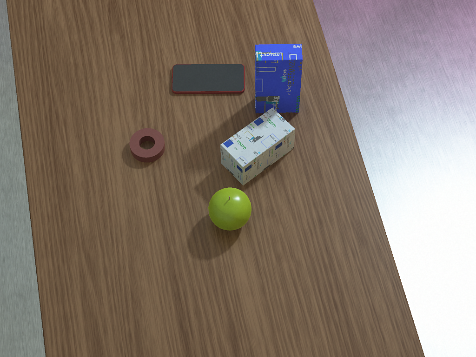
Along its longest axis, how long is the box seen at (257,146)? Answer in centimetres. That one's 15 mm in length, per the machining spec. I think there's been a mix-up: it looks like 15 cm, not 15 mm.
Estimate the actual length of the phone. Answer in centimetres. It's about 15 cm long.
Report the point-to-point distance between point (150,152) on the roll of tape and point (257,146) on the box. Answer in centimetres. That's roughly 22 cm.
